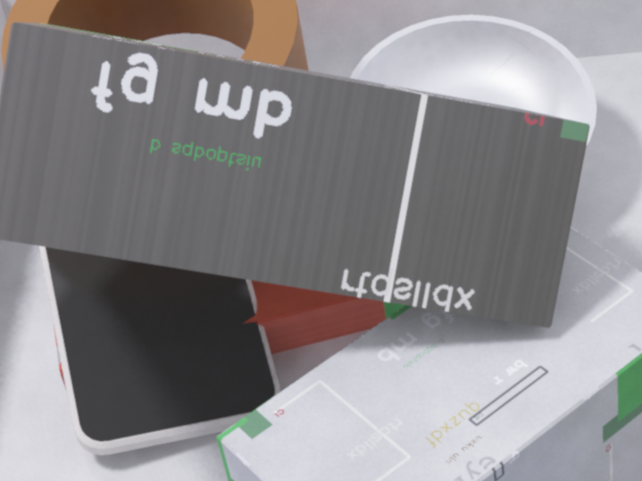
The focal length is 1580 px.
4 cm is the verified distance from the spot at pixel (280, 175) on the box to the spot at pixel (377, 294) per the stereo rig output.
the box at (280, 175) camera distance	40 cm.
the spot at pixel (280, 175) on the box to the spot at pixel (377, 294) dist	4 cm.
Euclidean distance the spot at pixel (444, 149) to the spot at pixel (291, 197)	4 cm.
